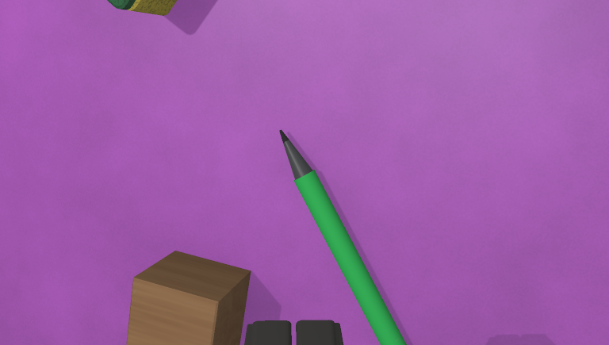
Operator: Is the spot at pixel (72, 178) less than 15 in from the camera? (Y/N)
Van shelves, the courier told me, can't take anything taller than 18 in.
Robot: Y.
